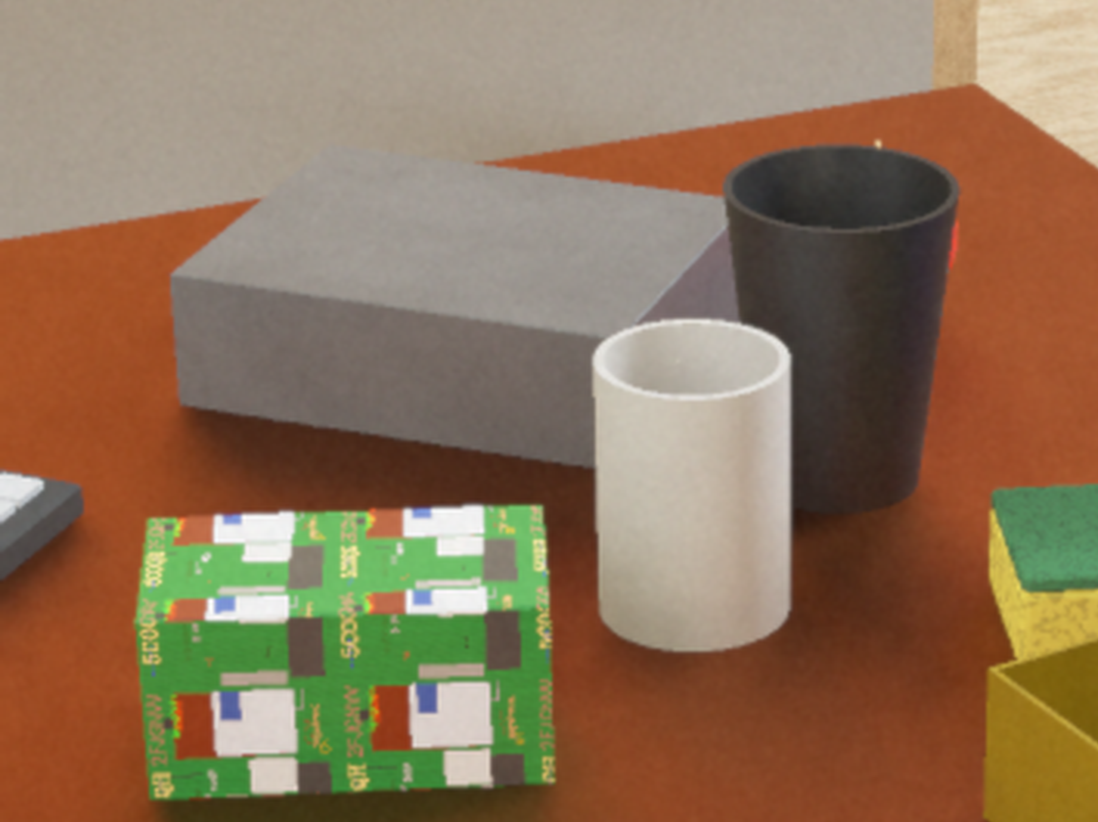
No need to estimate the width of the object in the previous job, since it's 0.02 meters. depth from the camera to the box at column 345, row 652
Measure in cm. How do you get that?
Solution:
Real size ≈ 12.4 cm
Edge pixels: (141, 660), (547, 643)
Size in the image = √((547 - 141)² + (660 - 643)²) = 406 px
Focal length ≈ 4060 px
Distance from the camera = focal length × real size / size in the image = 4060 × 12.4 / 406 = 124.0 cm
